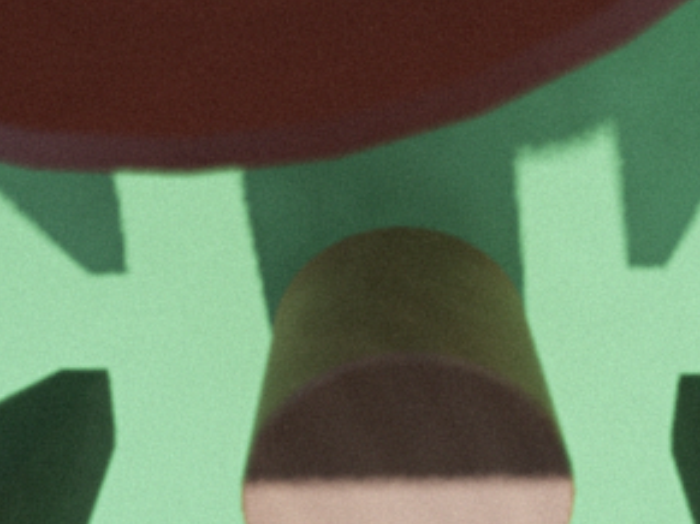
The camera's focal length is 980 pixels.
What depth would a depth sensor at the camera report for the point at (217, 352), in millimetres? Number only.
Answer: 130
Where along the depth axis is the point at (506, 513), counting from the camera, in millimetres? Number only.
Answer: 99
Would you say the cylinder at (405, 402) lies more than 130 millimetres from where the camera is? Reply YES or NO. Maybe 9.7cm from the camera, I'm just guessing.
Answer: NO
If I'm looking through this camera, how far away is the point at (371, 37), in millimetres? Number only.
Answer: 81
